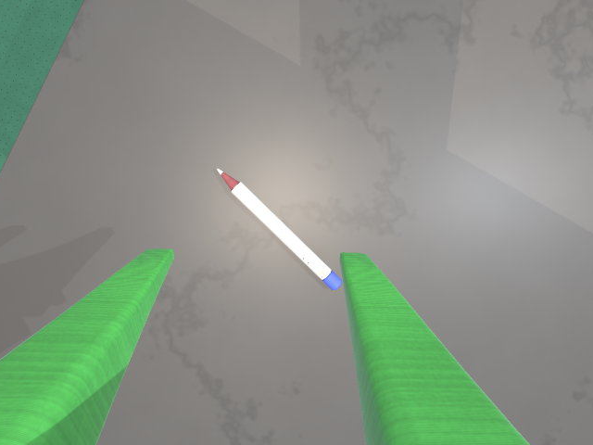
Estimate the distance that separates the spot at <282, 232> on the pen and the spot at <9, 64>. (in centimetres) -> 134.5 centimeters
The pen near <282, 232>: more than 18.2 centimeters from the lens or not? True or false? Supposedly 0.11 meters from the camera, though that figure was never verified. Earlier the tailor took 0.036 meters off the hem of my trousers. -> True
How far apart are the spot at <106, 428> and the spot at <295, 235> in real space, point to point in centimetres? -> 21.1 centimeters
